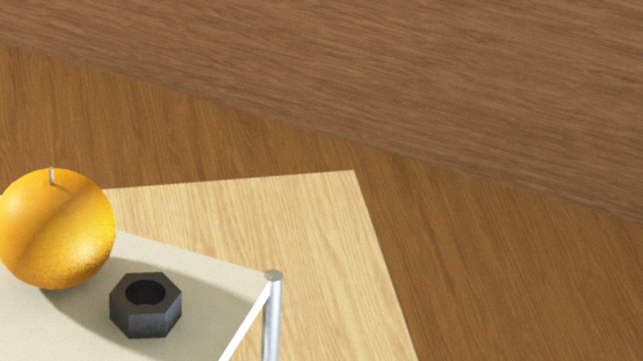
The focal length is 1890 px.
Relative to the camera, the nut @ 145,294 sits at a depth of 970 millimetres.
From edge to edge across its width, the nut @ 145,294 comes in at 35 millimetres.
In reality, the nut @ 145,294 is 35 millimetres wide.
